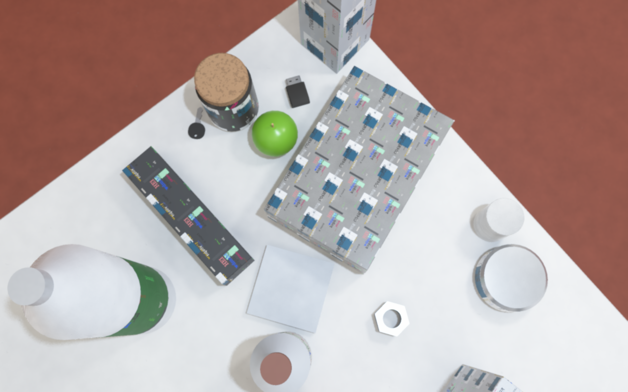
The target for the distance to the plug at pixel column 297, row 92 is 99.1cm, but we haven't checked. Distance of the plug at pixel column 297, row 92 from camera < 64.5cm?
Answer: no
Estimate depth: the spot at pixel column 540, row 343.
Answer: 75.2cm or so.
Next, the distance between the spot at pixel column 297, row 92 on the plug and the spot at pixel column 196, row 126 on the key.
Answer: Straight line: 14.7cm.
